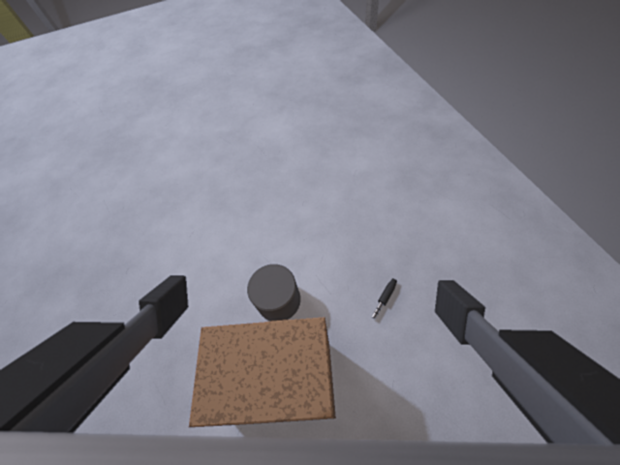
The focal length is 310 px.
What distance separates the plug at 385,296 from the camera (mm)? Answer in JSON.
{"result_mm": 238}
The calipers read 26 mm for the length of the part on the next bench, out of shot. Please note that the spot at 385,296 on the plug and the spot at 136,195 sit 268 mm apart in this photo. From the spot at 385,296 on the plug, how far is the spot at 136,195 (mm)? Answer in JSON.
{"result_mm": 268}
